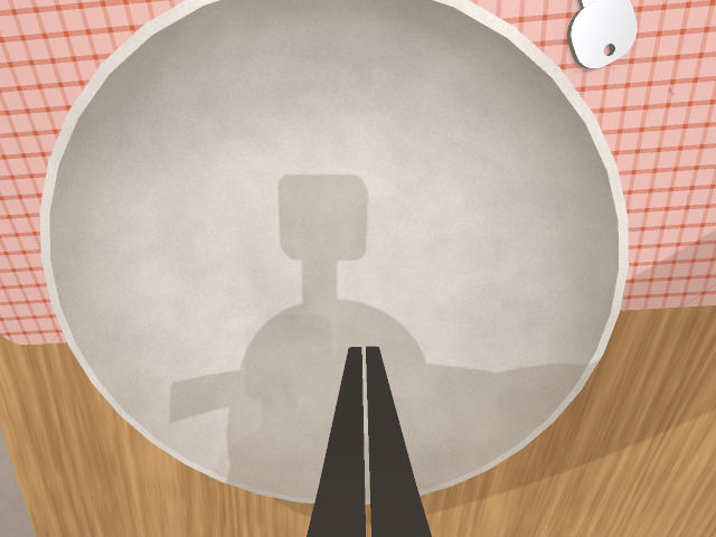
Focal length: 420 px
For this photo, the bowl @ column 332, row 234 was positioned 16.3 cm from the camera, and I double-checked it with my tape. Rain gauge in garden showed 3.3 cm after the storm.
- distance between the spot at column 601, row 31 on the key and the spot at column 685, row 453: 20.4 cm
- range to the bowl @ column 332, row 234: 16.3 cm
